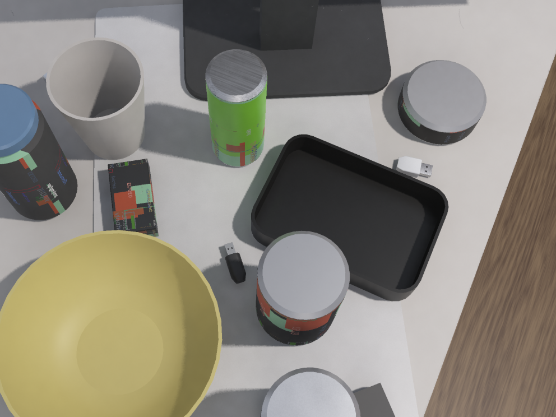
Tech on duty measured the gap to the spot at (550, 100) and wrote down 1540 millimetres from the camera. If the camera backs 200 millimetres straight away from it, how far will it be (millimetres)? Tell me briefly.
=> It works out to 1740 millimetres.
